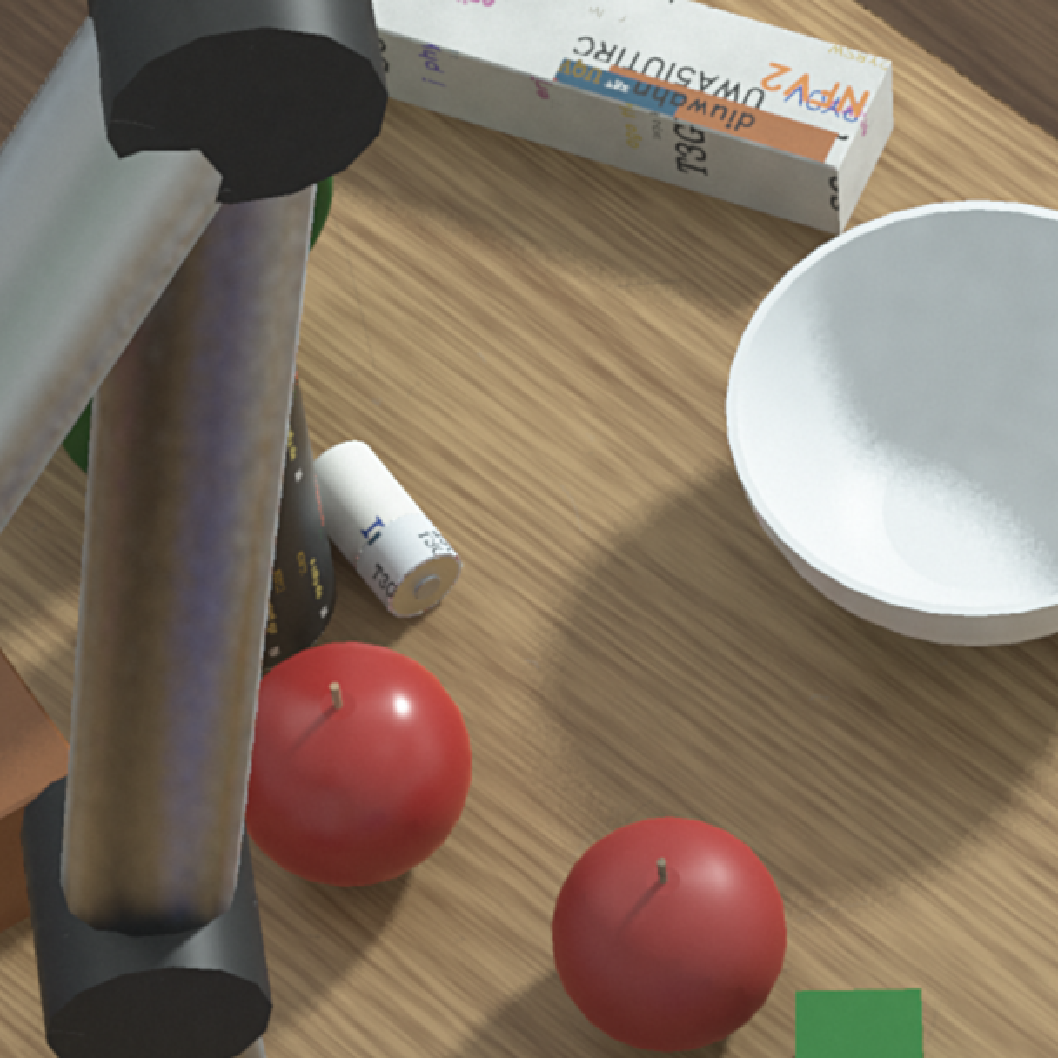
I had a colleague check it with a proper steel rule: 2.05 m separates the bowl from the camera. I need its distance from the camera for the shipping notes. You said it's 2.05 m.
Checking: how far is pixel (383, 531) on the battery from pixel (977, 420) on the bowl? I get 0.2 m.
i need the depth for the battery That's 2.01 m.
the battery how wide 0.03 m
